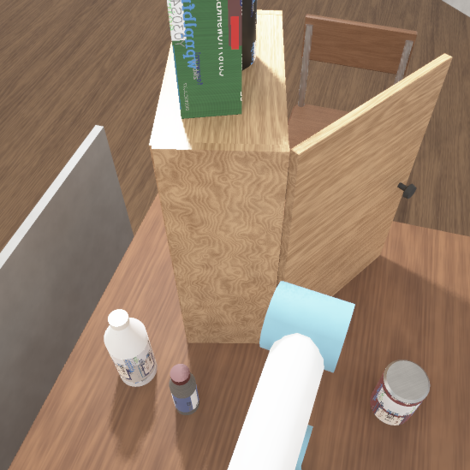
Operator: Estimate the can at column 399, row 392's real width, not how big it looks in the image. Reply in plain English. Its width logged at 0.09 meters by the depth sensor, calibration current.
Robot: 0.09 meters
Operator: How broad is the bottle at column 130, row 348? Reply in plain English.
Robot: 0.08 meters
